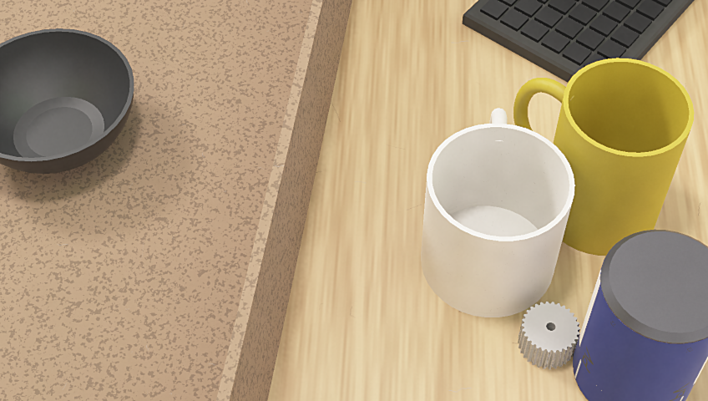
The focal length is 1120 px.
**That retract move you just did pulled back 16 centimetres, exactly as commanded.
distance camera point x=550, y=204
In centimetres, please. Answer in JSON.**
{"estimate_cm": 73.6}

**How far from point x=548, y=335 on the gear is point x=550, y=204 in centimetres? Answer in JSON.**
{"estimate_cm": 8.9}

